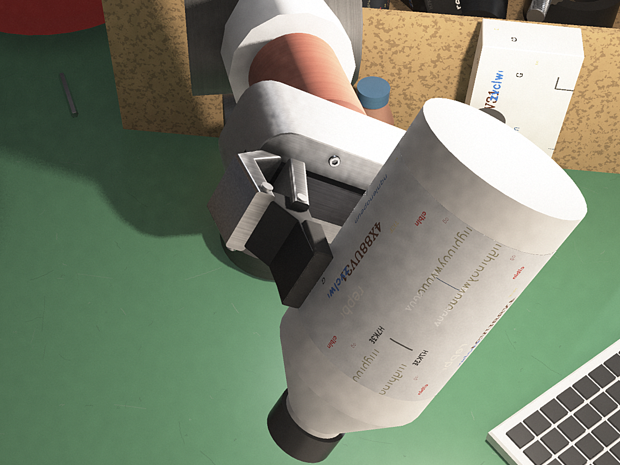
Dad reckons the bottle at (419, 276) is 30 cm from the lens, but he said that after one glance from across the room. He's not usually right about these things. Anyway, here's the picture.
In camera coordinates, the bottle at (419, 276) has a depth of 29.1 cm.
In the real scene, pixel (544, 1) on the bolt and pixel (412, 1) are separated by 14.3 cm, point to point.
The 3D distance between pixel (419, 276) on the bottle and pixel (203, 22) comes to 24.6 cm.
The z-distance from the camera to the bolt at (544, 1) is 97.2 cm.
